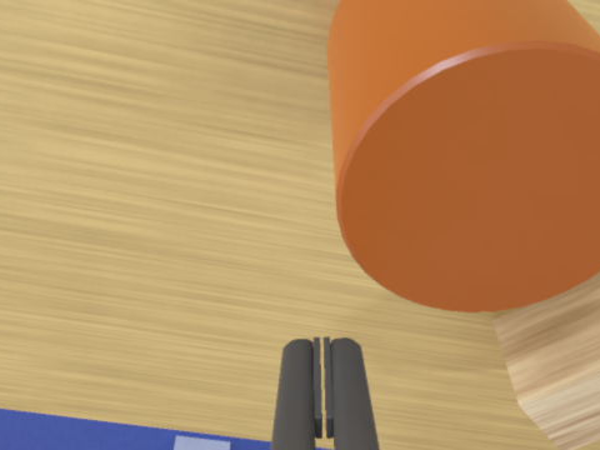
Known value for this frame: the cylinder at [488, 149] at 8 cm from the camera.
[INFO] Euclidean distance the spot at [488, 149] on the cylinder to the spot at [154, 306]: 11 cm.
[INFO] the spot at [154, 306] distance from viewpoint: 17 cm.
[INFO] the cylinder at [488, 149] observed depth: 8 cm.
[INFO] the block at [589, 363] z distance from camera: 15 cm.
